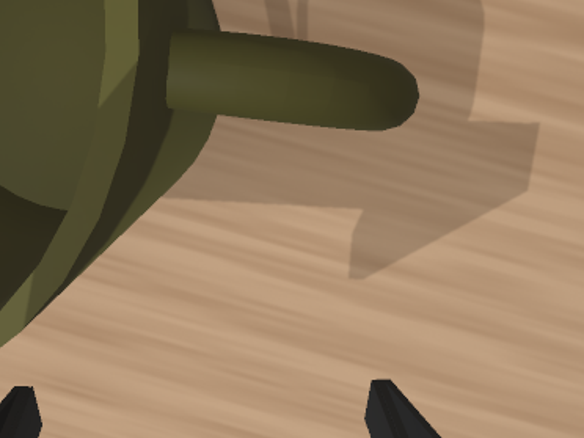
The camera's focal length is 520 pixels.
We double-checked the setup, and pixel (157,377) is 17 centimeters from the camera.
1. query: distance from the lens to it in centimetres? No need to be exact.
17 centimeters
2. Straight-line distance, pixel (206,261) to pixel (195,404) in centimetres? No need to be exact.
5 centimeters
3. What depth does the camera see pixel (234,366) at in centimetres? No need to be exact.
17 centimeters
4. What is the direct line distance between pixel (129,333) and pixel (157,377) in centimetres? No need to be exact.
2 centimeters
